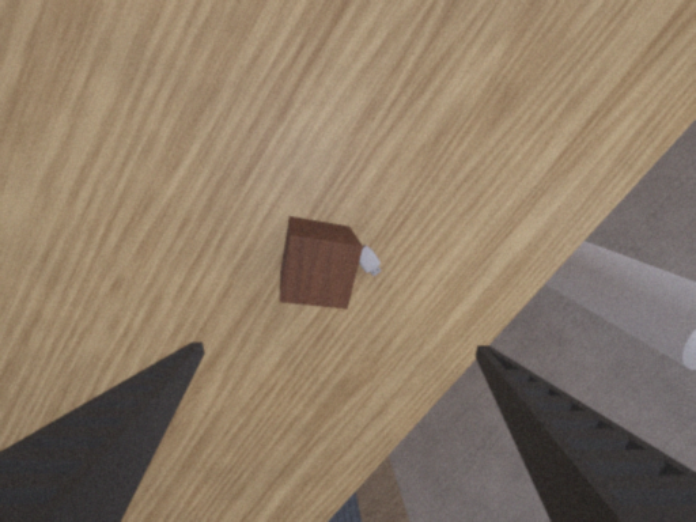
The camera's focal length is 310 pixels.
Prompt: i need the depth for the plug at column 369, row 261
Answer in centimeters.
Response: ~23.5cm

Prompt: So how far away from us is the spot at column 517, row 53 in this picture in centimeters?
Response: ~20.5cm

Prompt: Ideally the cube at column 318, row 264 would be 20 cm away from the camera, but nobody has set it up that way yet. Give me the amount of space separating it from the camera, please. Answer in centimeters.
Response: ~18.8cm

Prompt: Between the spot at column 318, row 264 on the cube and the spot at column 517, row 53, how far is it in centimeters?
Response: ~19.1cm

